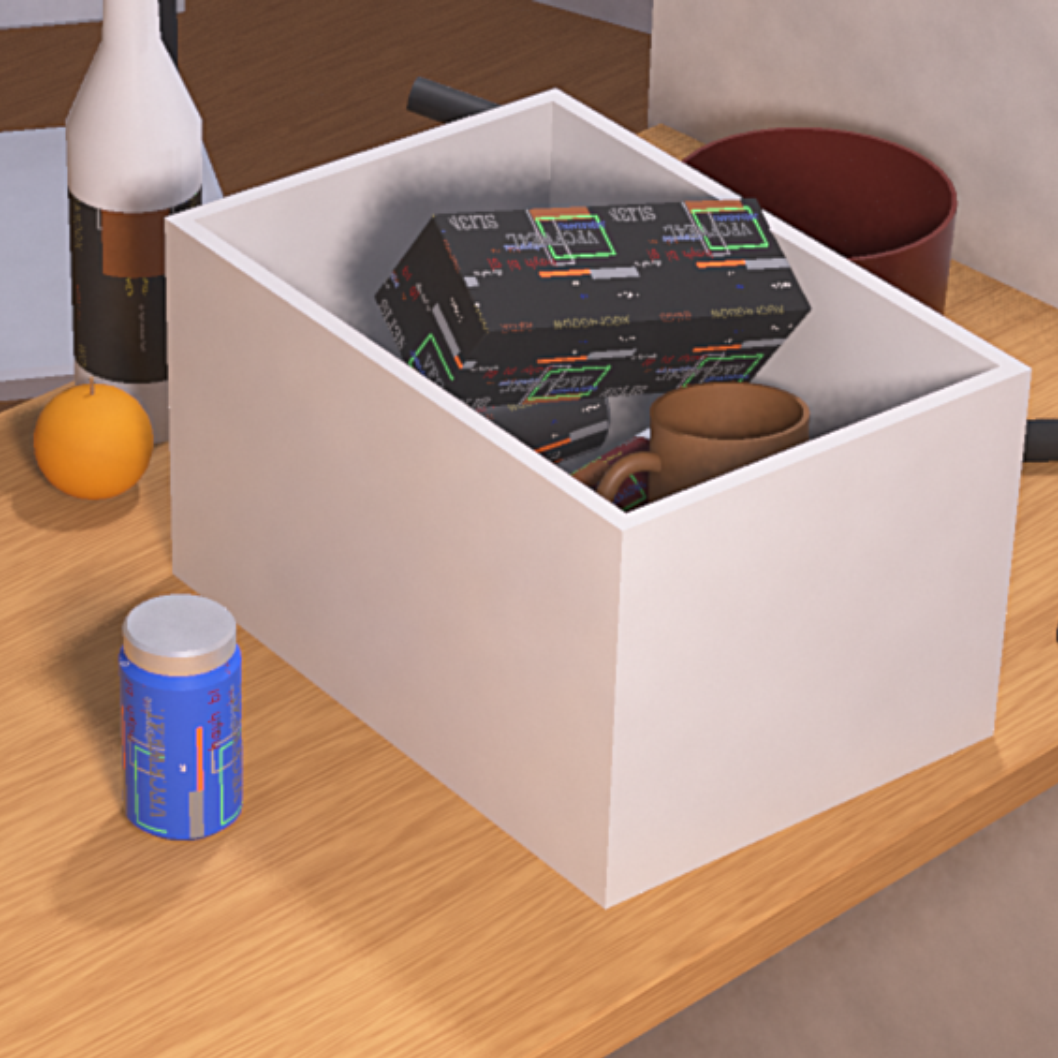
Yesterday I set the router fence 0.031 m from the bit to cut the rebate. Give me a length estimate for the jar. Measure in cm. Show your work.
Distance from the camera: about 222.1 cm
Edge pixels: (179, 594), (182, 839)
Apparent size = sqrt((182 - 179)^2 + (839 - 594)^2) = 245 px
Focal length: about 4460 px
Real size = distance from the camera * apparent size / focal length = 222.1 * 245 / 4460 = 12.2 cm
